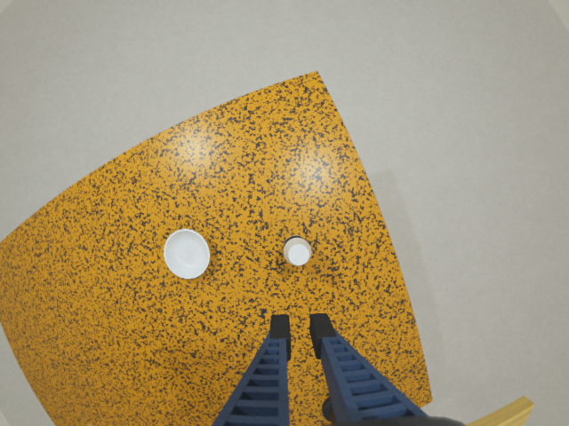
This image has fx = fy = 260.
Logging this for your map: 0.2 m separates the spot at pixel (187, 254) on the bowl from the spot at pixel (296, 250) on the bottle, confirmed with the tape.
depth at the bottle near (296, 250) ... 0.318 m.
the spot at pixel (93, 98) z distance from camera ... 1.07 m.
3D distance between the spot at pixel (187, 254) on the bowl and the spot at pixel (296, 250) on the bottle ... 0.2 m.
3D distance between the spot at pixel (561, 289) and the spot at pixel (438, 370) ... 1.208 m.
